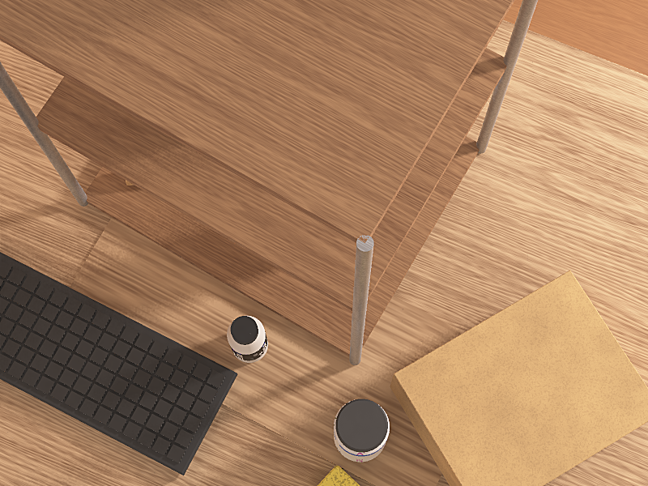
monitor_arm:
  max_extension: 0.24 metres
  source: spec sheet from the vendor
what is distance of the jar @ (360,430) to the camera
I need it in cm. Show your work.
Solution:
Physical size ≈ 5.8 cm
Edge pixels: (334, 430), (389, 430)
Apparent size = 389 - 334 = 55 px
Focal length ≈ 1240 px
Depth = focal length · physical size / apparent size = 1240 · 5.8 / 55 = 130.8 cm
